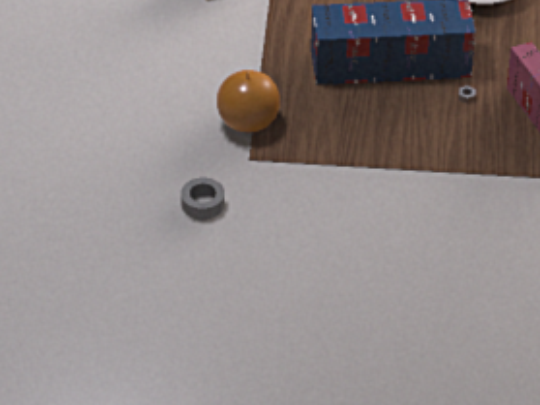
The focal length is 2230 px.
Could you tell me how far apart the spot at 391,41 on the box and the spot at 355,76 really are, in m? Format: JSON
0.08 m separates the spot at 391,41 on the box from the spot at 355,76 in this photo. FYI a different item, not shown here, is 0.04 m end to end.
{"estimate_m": 0.08}
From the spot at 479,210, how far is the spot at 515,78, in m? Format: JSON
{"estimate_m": 0.24}
